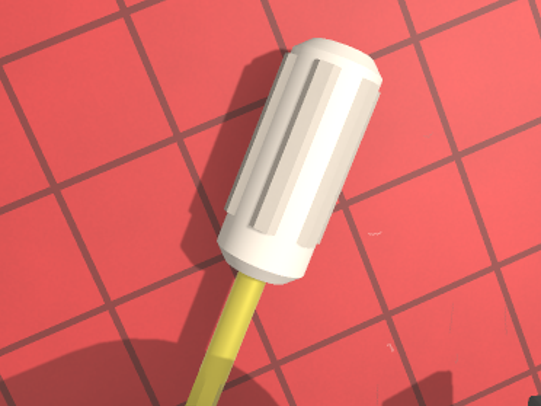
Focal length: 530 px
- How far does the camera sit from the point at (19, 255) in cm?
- 11.9 centimetres
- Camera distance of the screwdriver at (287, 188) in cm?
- 10.3 centimetres
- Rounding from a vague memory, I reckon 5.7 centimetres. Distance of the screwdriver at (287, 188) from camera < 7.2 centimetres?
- no
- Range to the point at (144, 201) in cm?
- 12.1 centimetres
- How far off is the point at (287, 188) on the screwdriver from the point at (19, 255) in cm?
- 6.3 centimetres
